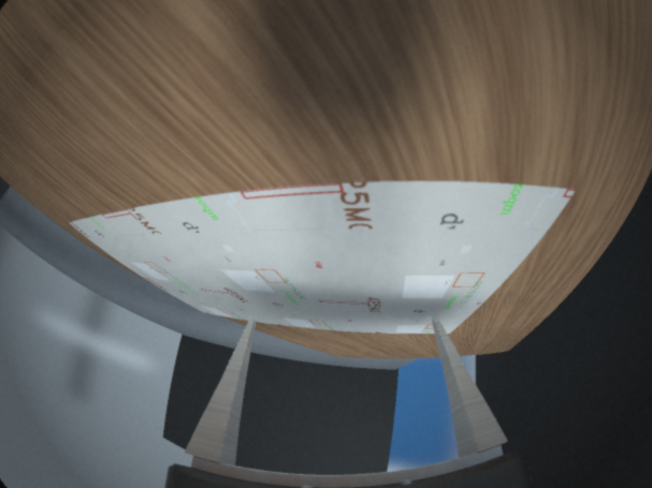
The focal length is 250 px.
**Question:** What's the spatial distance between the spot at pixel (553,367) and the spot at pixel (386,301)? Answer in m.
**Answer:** ~0.565 m

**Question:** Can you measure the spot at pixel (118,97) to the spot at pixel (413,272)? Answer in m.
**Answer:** ~0.134 m

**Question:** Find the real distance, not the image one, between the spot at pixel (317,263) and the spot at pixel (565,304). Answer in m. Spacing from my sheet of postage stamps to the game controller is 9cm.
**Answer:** ~0.585 m

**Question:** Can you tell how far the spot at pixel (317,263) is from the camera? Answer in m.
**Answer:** ~0.118 m

